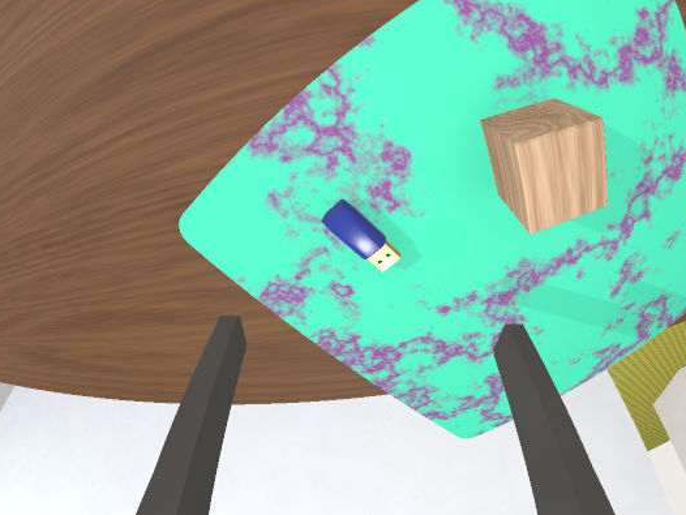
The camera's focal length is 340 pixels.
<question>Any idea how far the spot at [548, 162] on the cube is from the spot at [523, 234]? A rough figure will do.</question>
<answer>7 centimeters</answer>
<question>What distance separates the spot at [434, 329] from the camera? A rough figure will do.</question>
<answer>I'd say 20 centimeters.</answer>
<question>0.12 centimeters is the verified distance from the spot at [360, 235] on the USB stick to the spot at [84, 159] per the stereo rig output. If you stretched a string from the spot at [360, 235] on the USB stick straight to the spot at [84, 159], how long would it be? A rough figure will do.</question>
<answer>Roughly 15 centimeters. The 0.12 centimeters figure must have the wrong number or unit.</answer>
